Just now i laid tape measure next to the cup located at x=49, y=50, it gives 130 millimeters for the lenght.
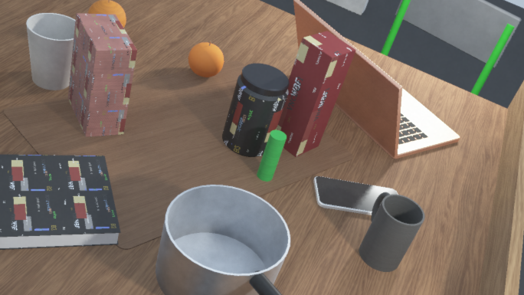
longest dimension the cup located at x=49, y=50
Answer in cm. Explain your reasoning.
Actual size = 13.0 cm (your figure)
There's nothing to calculate: the length is 13.0 cm.
